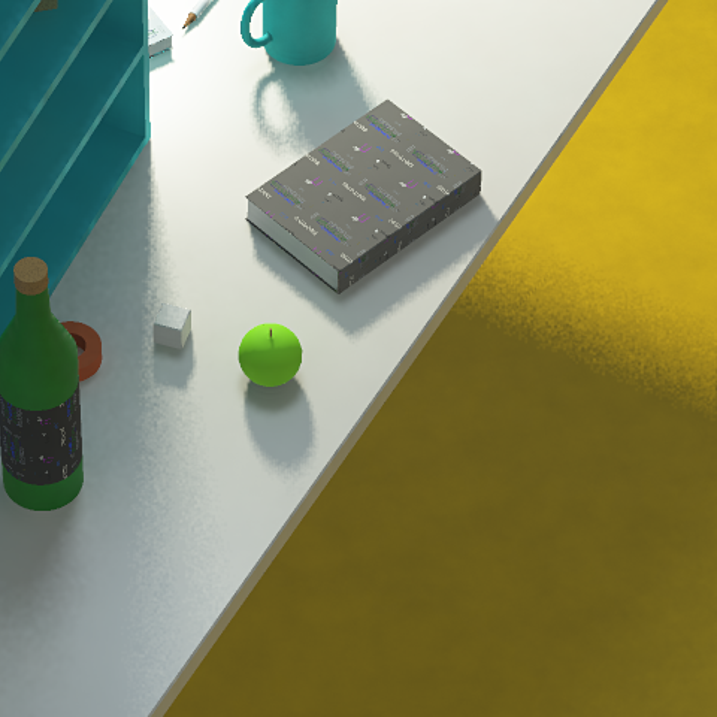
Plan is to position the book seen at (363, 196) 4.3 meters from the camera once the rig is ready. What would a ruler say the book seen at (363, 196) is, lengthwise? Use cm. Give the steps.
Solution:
Depth ≈ 371.7 cm
Edges: (284, 250), (439, 140)
Size in pixels = √((439 - 284)² + (250 - 140)²) = 190 px
Focal length ≈ 3750 px
Physical size = depth × size in pixels / focal length = 371.7 × 190 / 3750 = 18.8 cm
